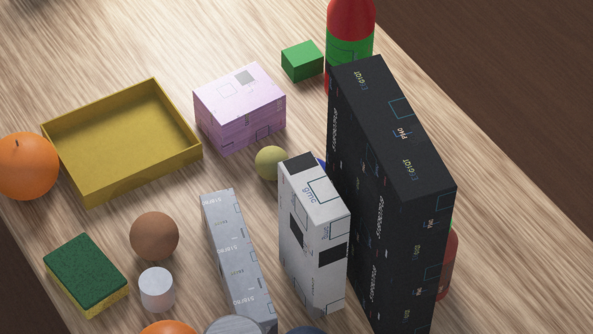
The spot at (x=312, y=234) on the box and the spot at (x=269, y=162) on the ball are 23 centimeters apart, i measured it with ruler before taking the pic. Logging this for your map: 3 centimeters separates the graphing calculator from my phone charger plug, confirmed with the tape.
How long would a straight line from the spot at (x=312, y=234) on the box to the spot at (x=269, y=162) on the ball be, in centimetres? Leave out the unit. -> 23
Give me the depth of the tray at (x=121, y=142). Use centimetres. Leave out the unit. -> 138.9
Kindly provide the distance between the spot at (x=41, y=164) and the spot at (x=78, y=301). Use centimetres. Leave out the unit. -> 17.6
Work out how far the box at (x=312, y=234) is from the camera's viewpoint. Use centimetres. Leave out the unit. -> 111.3
